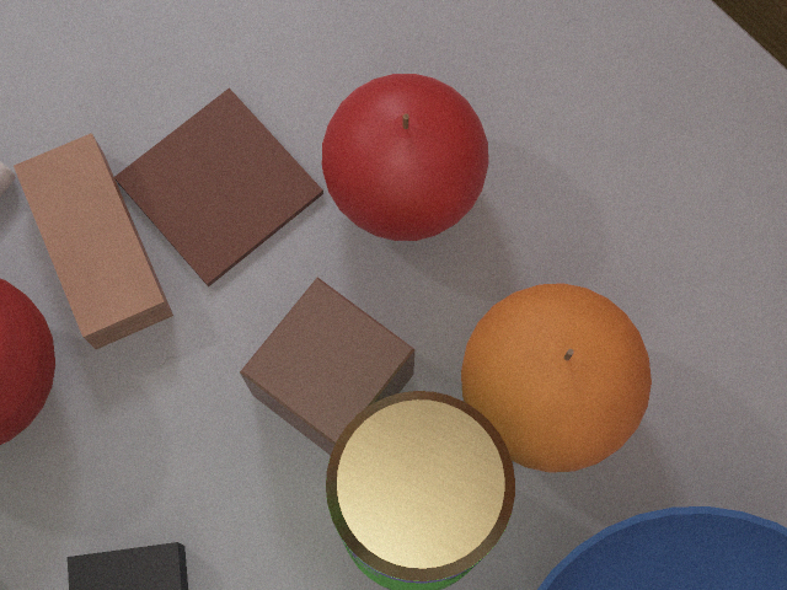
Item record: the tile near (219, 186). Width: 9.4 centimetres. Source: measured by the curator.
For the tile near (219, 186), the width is 9.4 centimetres.
